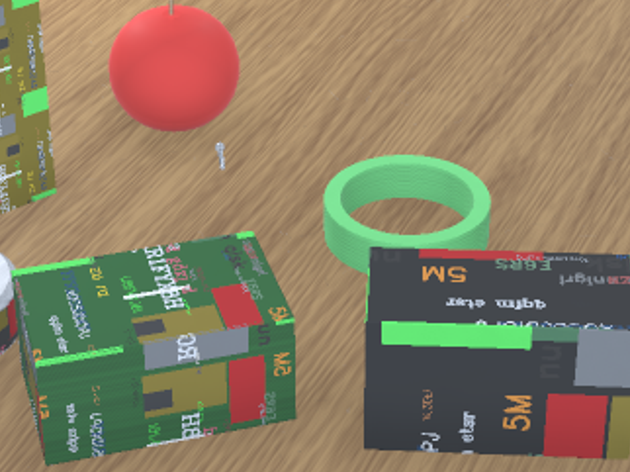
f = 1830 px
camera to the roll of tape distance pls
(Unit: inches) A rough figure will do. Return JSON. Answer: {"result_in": 42}
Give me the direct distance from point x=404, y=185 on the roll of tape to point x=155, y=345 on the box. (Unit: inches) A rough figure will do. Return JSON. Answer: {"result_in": 10}
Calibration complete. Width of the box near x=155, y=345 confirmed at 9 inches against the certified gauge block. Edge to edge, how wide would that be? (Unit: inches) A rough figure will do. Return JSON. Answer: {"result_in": 9}
